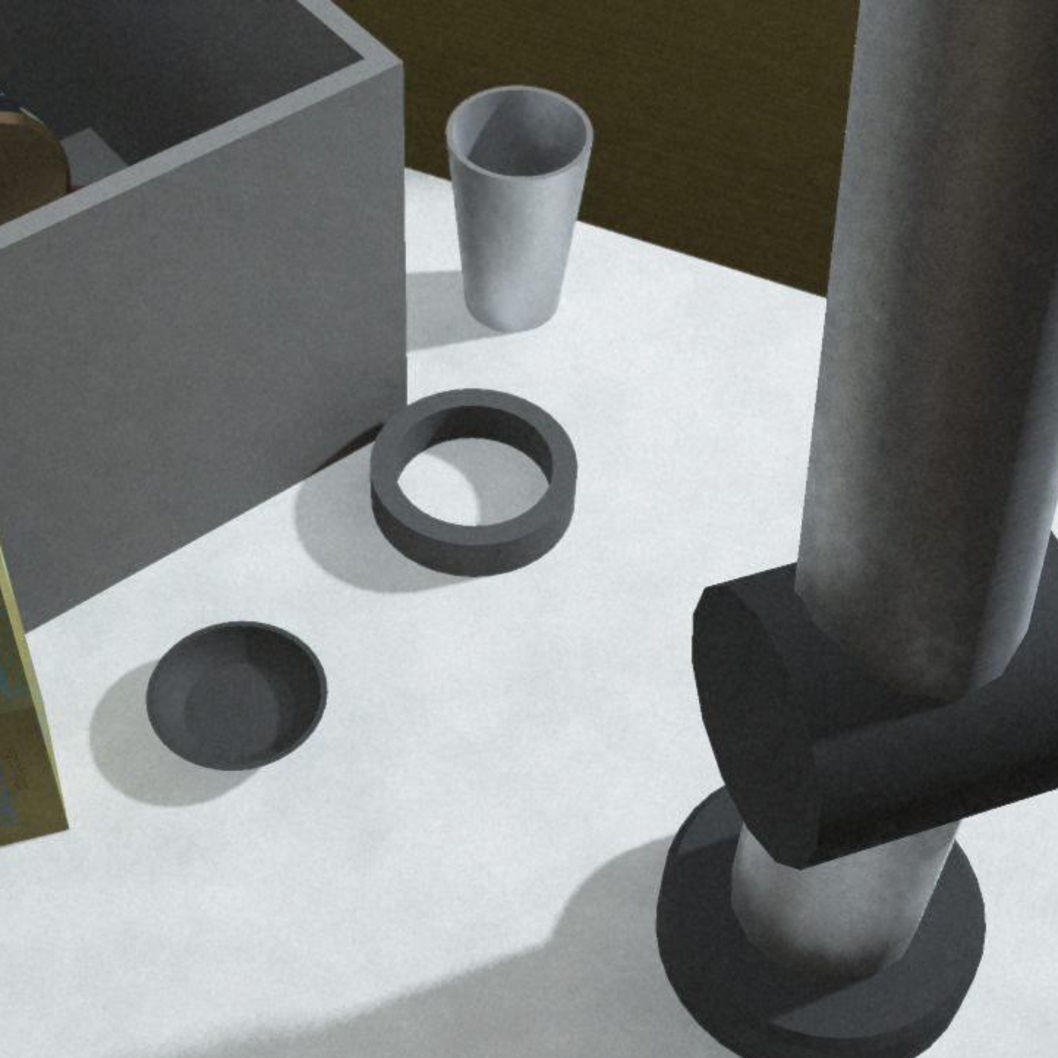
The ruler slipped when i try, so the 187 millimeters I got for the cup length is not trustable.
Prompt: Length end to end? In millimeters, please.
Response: It comes to about 124 millimeters.

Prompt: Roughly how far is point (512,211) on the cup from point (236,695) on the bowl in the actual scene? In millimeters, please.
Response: Estimated: 270 millimeters.

